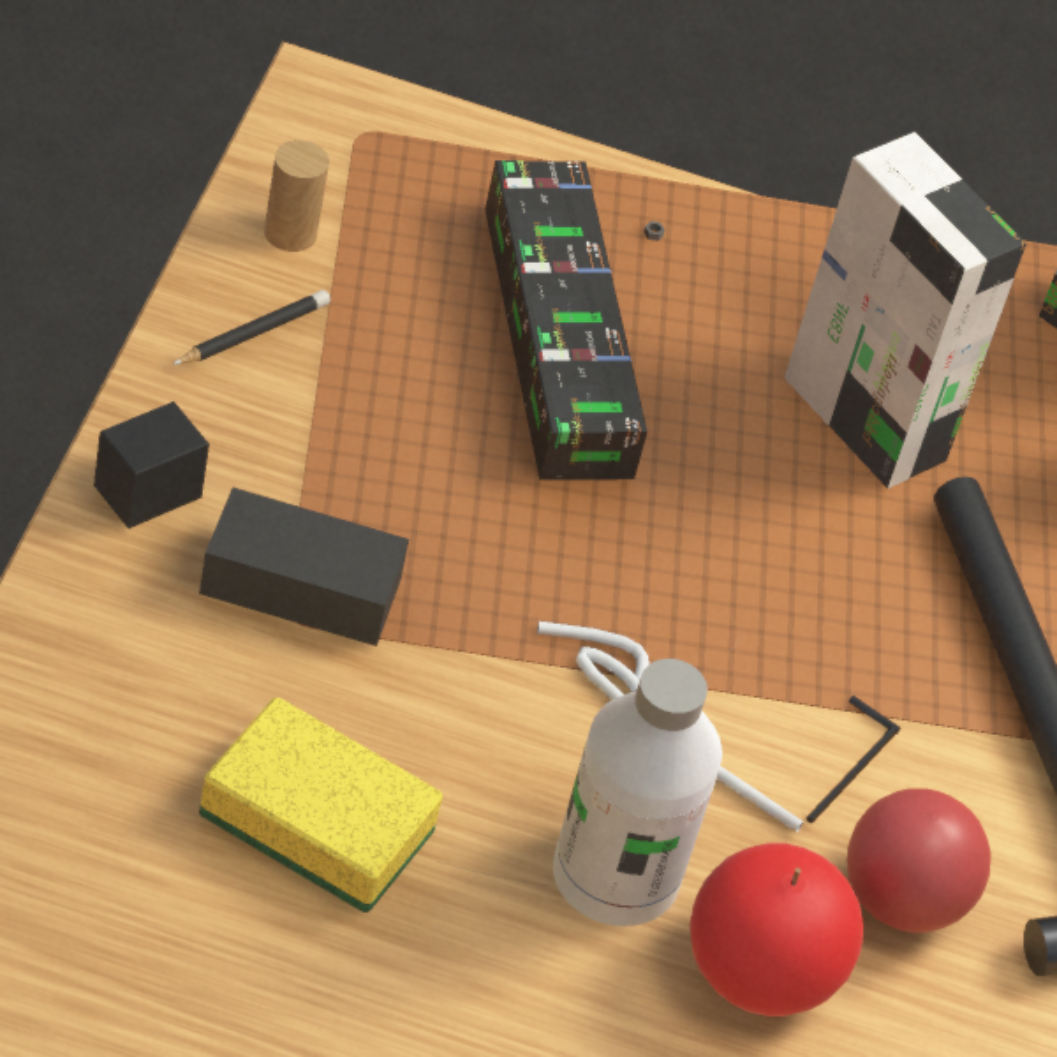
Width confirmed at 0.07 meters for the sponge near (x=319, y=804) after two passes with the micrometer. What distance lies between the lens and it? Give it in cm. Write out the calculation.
Actual size = 7.0 cm, as given
Edges: (284, 863), (355, 742)
Size in pixels = √((355 − 284)² + (863 − 742)²) = 140 px
Focal length ≈ 3690 px
Depth = focal length × actual size / size in pixels = 3690 × 7.0 / 140 = 184.5 cm
